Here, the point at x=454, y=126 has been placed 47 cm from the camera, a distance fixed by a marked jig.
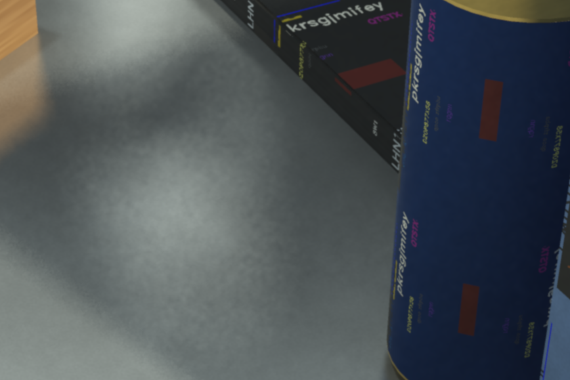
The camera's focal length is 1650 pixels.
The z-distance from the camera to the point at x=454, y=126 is 47 cm.
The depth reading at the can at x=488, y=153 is 47 cm.
